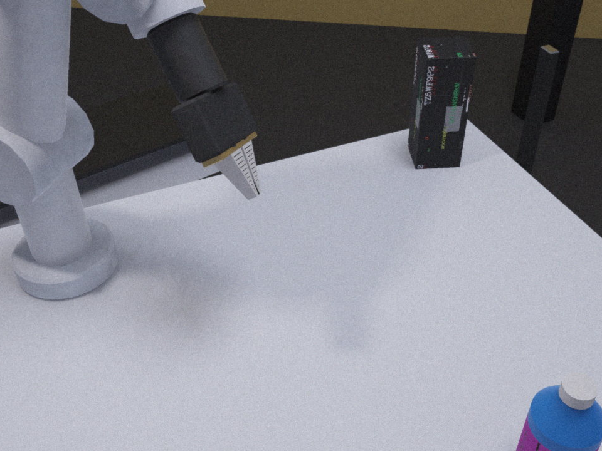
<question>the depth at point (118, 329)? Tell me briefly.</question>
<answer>84.2 centimeters, roughly.</answer>
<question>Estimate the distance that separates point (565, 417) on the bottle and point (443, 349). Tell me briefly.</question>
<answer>Straight line: 22.1 centimeters.</answer>
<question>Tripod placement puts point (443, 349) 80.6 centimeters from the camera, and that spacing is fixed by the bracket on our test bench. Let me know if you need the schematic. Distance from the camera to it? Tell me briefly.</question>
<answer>80.6 centimeters, as you mentioned.</answer>
